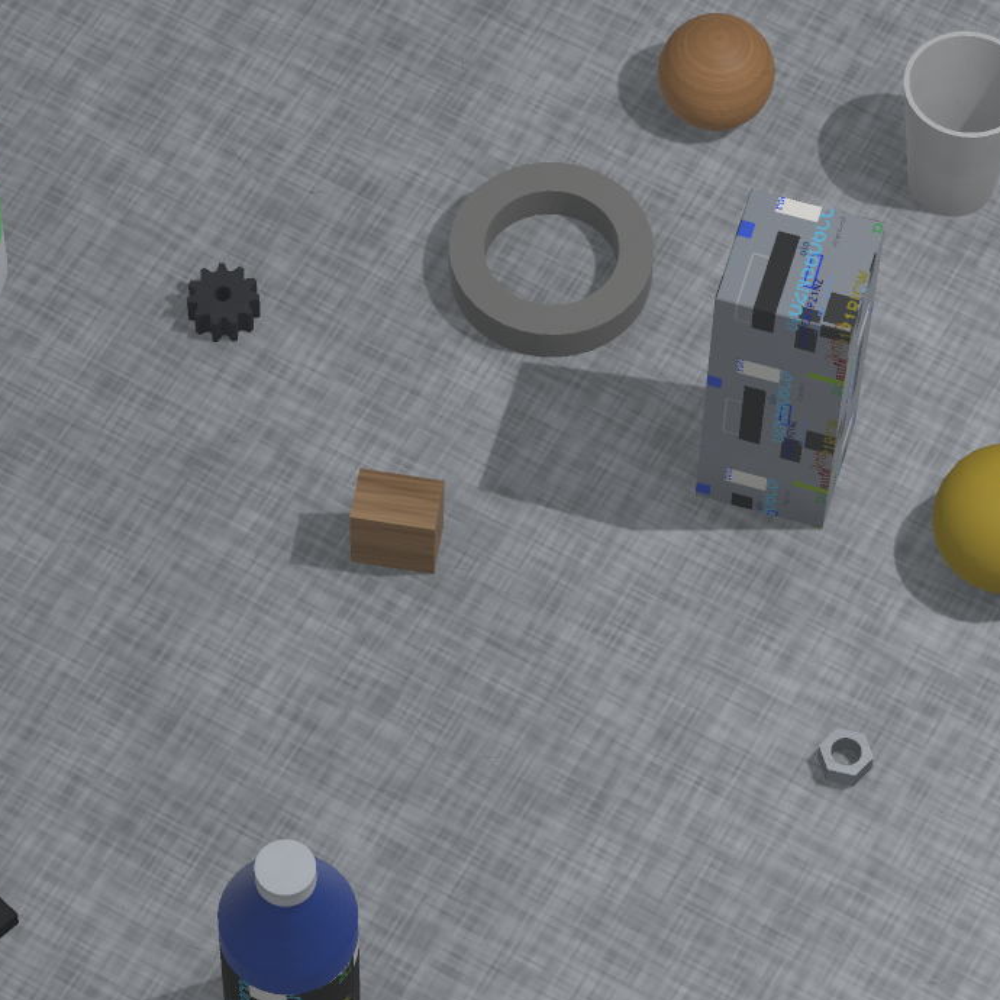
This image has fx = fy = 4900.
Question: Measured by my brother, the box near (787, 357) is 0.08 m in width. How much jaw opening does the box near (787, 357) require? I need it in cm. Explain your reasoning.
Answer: Physical span ~ 8.0 cm (your figure)
There's nothing to calculate: the width is 8.0 cm.
